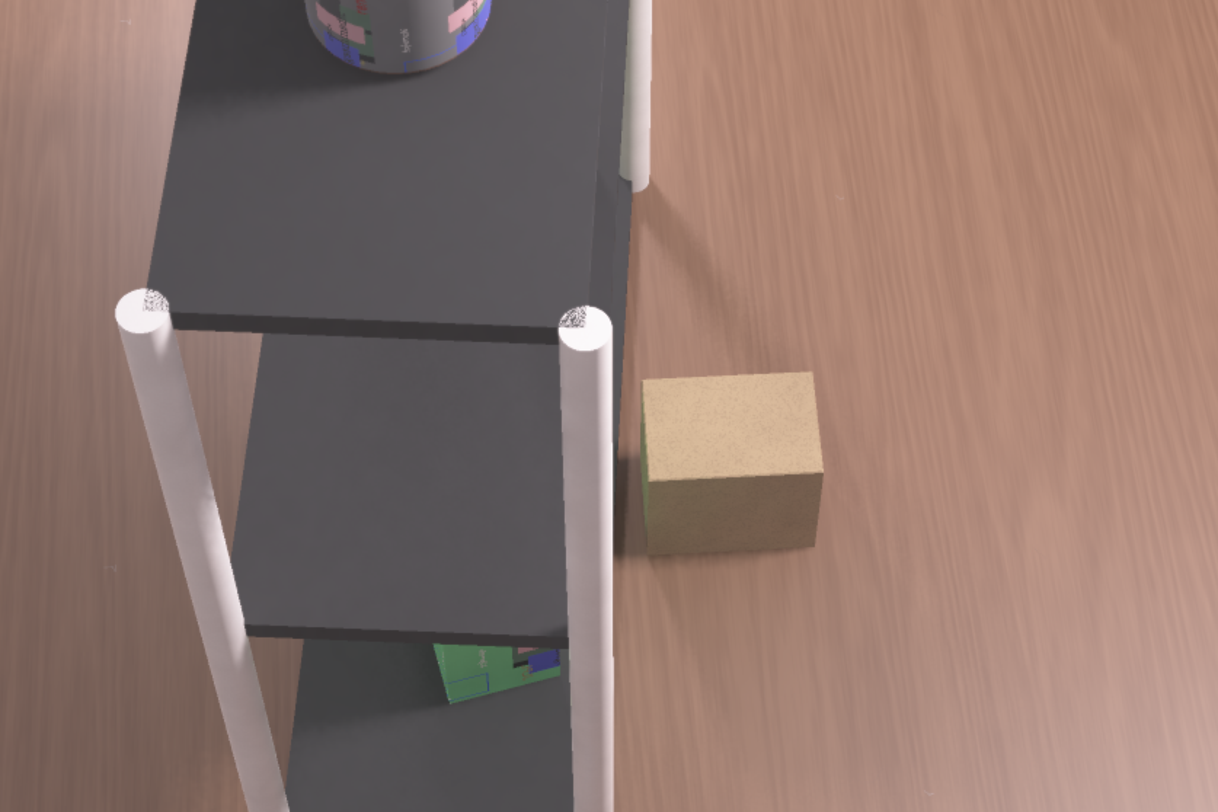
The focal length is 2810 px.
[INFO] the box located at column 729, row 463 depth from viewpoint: 1.52 m
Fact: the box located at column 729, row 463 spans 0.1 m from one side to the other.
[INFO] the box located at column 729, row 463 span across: 0.1 m
